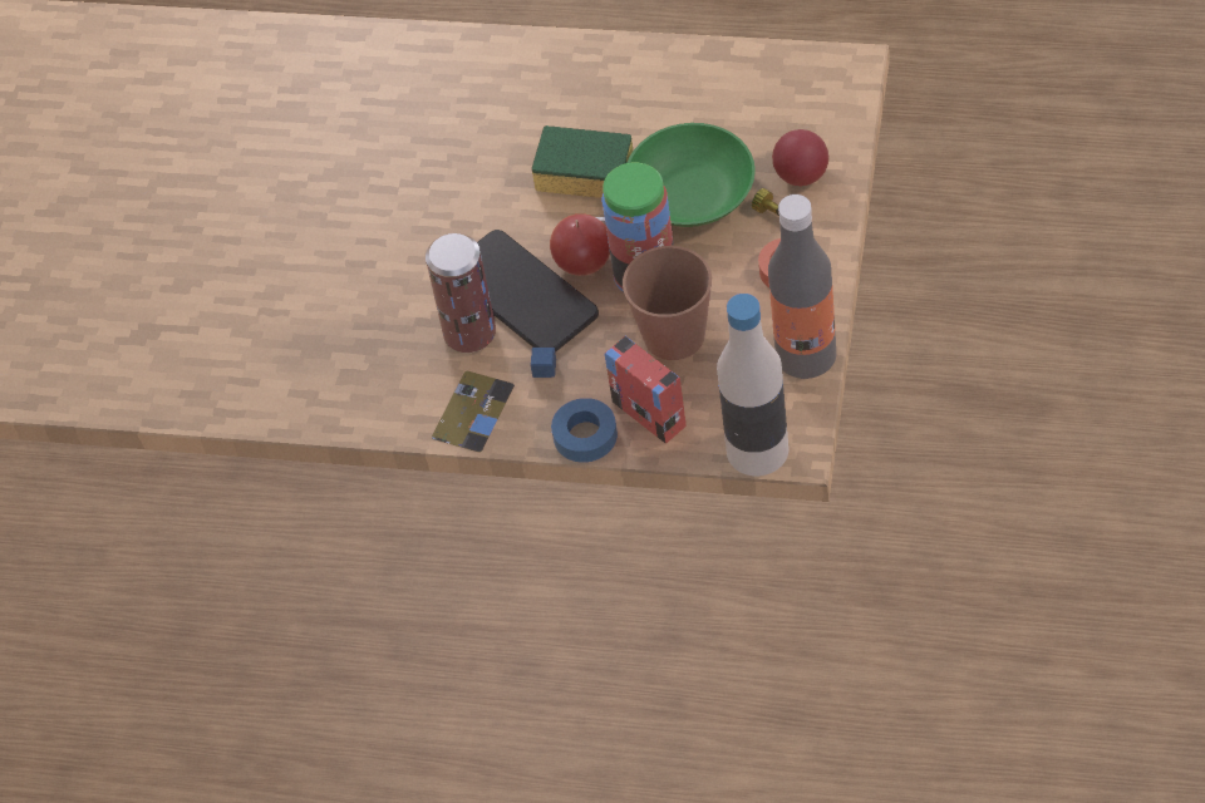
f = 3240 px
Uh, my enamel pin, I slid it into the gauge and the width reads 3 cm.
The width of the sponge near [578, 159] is 9 cm.
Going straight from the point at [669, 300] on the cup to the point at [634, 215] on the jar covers 12 cm.
